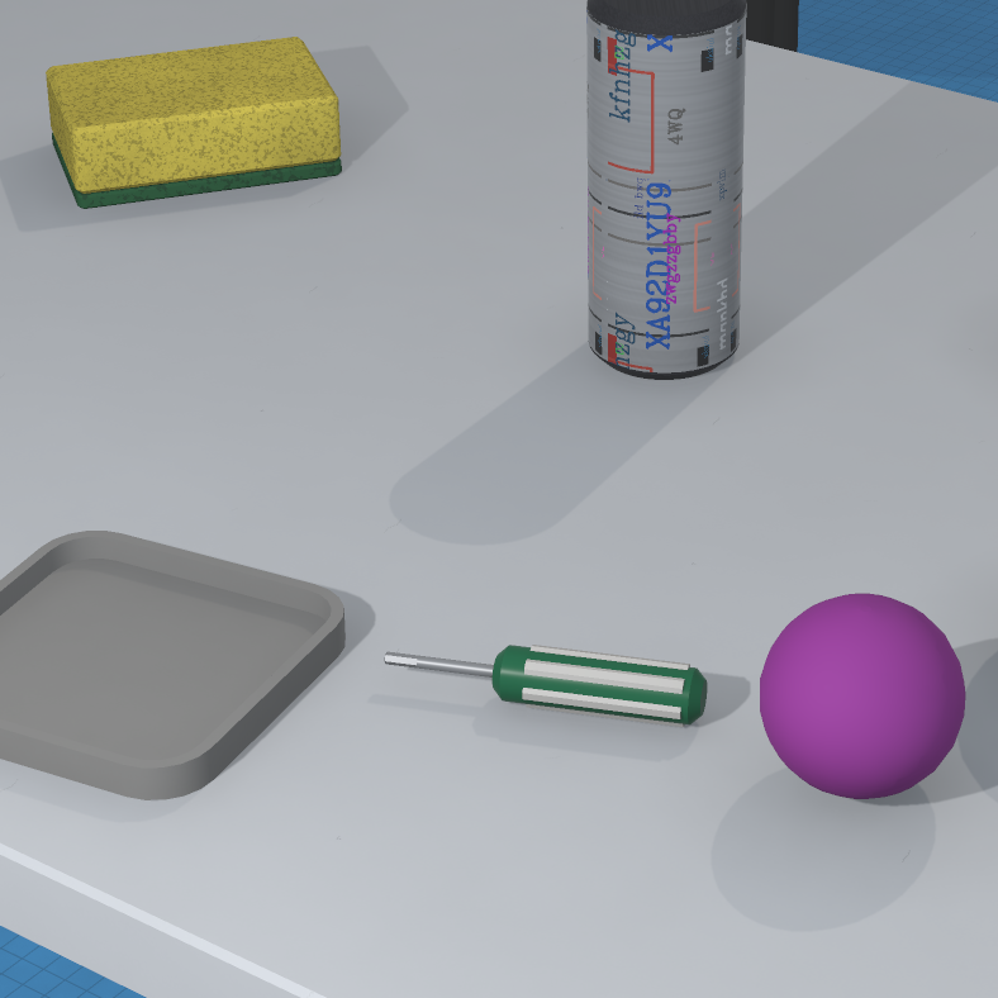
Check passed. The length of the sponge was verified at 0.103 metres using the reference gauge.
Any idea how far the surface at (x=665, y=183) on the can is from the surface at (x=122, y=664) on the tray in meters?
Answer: 0.231
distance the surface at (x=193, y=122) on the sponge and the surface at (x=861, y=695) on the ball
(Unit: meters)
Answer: 0.432
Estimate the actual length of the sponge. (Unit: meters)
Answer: 0.103
